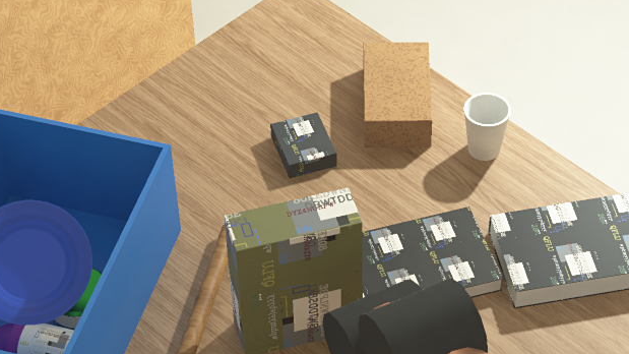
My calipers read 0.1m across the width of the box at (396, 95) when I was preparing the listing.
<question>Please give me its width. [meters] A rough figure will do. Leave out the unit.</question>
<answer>0.1</answer>
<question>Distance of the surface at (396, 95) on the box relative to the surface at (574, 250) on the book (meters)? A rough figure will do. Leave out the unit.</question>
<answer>0.4</answer>
